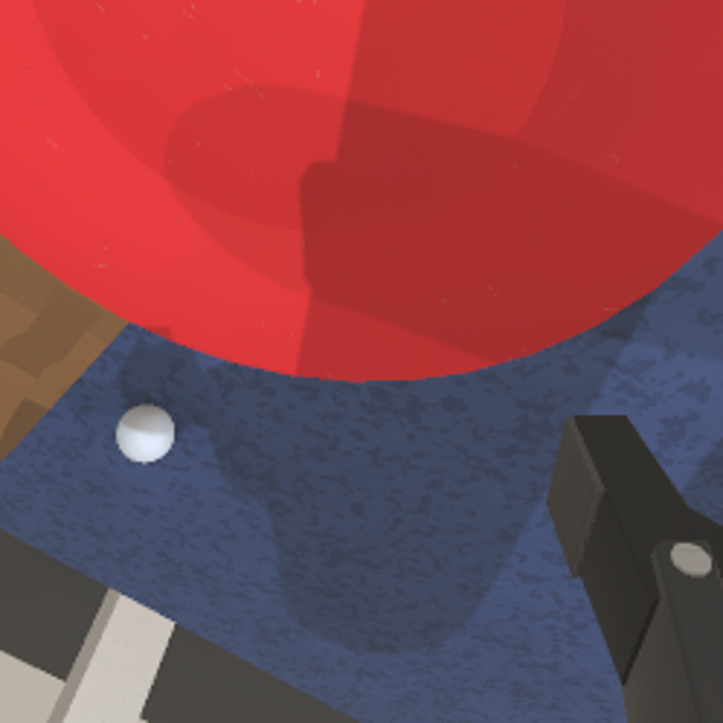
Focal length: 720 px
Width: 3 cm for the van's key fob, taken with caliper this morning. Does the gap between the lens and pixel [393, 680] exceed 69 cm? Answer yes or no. No
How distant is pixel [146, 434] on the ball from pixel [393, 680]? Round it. 31 cm
